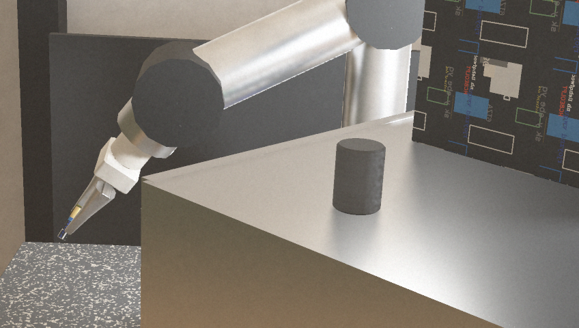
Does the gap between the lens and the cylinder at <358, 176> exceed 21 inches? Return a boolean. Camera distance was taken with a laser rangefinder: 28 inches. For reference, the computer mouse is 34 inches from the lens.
true
